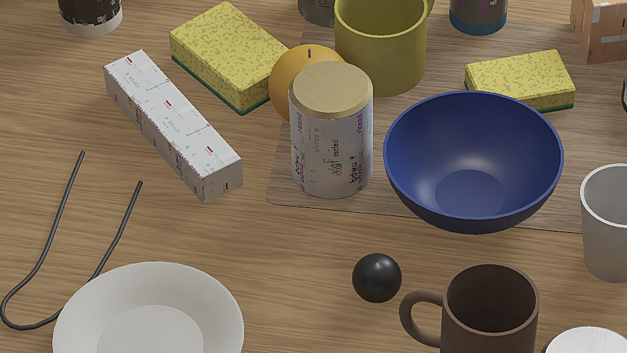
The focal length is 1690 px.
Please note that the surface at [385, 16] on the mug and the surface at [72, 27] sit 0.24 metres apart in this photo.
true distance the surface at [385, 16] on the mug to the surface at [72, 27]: 0.24 metres
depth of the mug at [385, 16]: 1.27 metres
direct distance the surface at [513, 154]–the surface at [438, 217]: 0.1 metres
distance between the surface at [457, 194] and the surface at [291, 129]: 0.12 metres
